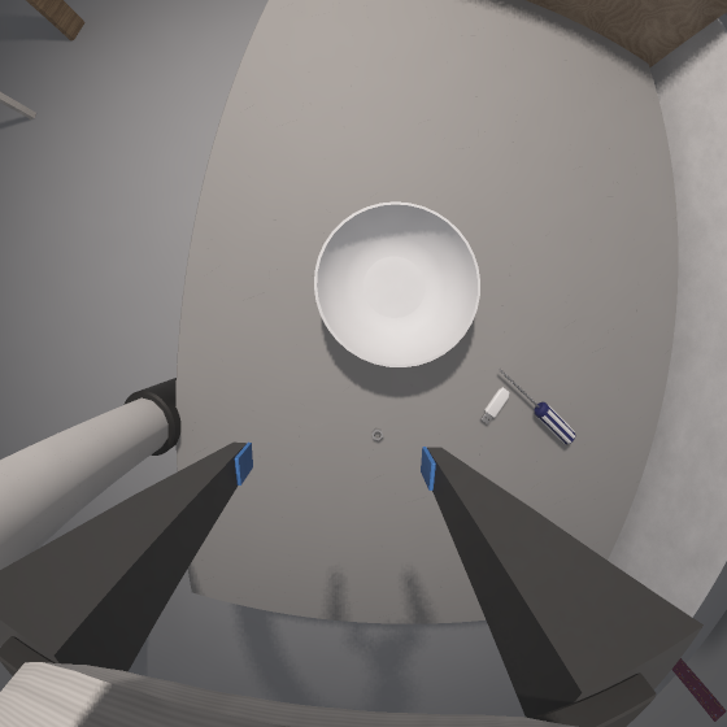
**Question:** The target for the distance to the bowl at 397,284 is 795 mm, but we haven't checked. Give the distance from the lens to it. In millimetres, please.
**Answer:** 389 mm.

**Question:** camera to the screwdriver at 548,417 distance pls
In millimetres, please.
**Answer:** Close to 397 mm.

